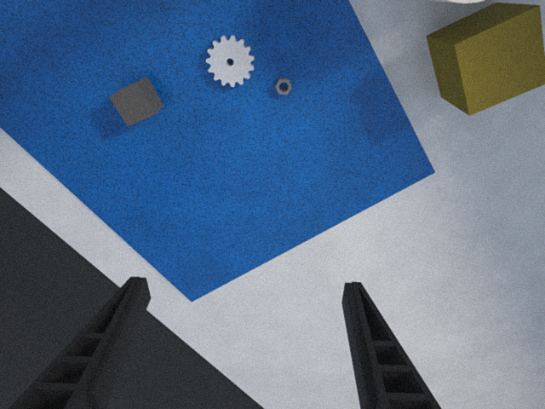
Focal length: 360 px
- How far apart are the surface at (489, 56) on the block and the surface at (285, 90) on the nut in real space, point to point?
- It's about 15.8 cm.
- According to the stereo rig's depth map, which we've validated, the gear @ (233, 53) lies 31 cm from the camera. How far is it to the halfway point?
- It works out to 15.5 cm.
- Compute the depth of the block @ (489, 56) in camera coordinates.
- Depth: 26.6 cm.
